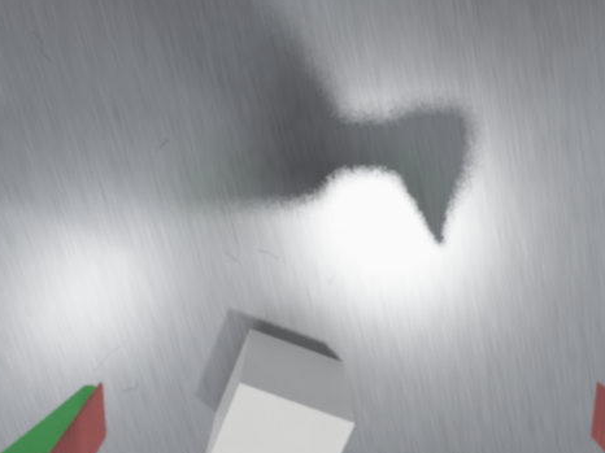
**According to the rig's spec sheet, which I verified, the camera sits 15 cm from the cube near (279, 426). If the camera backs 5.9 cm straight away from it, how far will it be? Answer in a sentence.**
That comes to 20.9 cm.

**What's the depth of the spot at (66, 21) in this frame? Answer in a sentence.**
Relative to the camera, the spot at (66, 21) sits at a depth of 15.4 cm.

